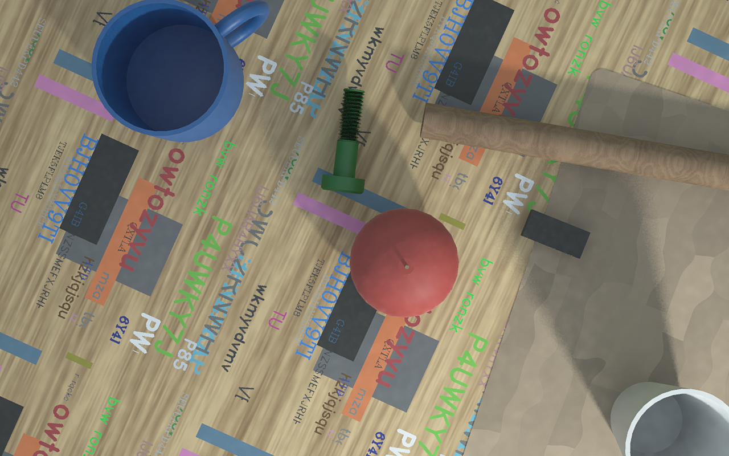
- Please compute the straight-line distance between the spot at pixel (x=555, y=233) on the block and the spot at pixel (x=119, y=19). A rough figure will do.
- 33cm
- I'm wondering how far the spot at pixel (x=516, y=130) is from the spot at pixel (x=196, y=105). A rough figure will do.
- 23cm
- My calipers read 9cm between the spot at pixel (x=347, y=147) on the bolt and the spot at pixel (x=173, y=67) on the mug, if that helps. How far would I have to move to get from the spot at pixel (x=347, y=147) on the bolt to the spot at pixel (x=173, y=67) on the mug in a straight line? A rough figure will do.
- 9cm
